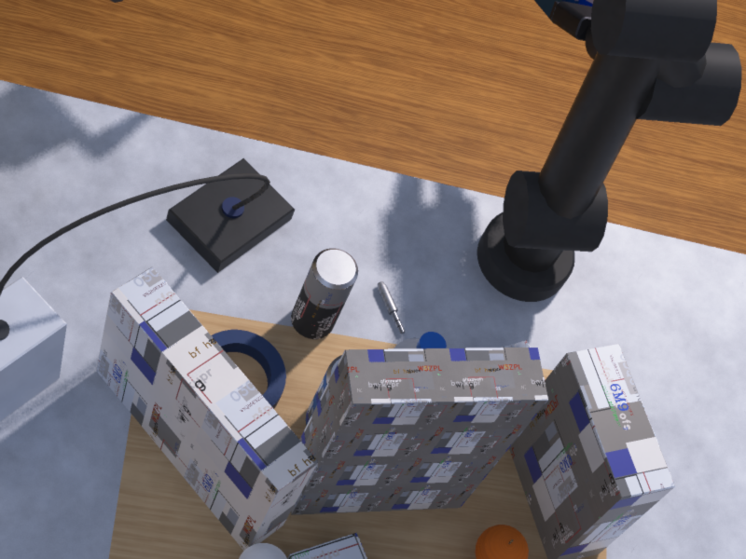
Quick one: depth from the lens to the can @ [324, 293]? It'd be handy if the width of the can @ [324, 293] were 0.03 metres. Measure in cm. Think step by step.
Actual size ≈ 5.1 cm
Opposite edges: (303, 284), (344, 303)
Size in the image = √((344 − 303)² + (303 − 284)²) = 45 px
Focal length ≈ 1500 px
Depth = focal length × actual size ÷ size in the image = 1500 × 5.1 ÷ 45 = 170.0 cm
